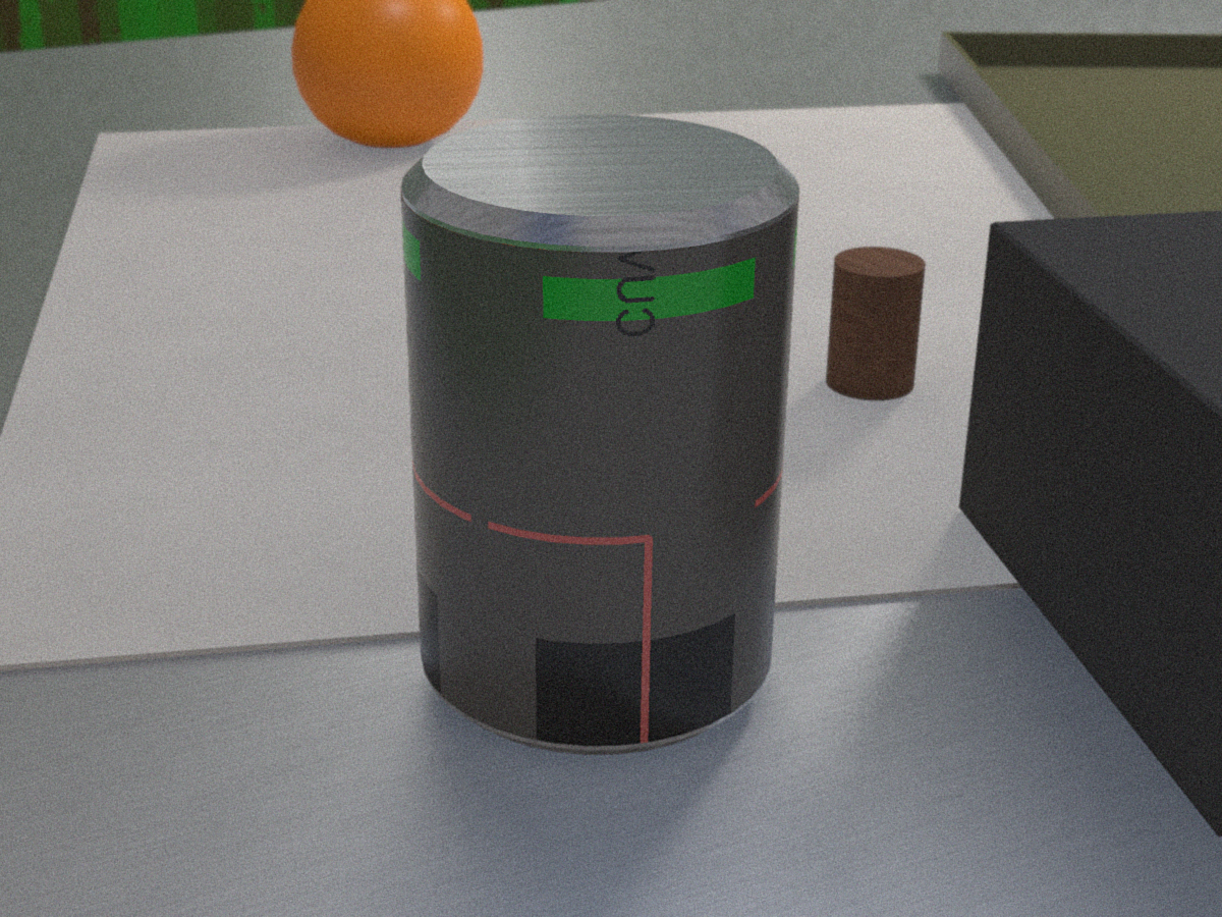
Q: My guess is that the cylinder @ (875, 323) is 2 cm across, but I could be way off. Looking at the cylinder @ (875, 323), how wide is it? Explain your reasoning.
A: Depth ≈ 49.3 cm
Edges: (830, 319), (918, 327)
Size in the image = √((918 - 830)² + (327 - 319)²) = 88 px
Focal length ≈ 1750 px
True size = depth × size in the image / focal length = 49.3 × 88 / 1750 = 2.5 cm
